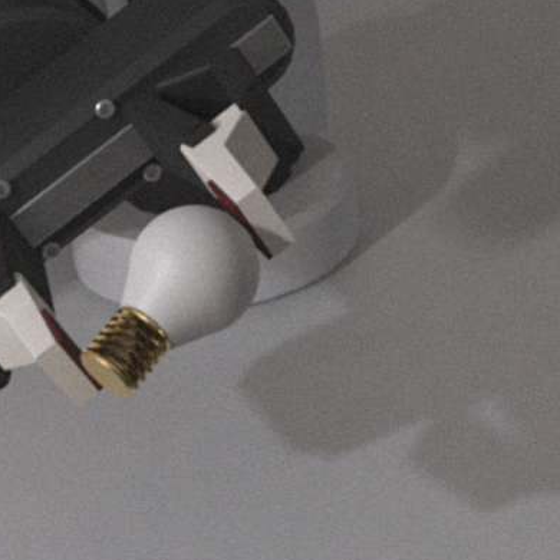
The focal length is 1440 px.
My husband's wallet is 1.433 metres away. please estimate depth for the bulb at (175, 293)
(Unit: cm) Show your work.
True size ≈ 4.1 cm
Edge pixels: (135, 389), (223, 213)
Size in the image = sqrt((223 - 135)^2 + (389 - 213)^2) = 197 px
Depth = focal length * true size / size in the image = 1440 * 4.1 / 197 = 30.0 cm
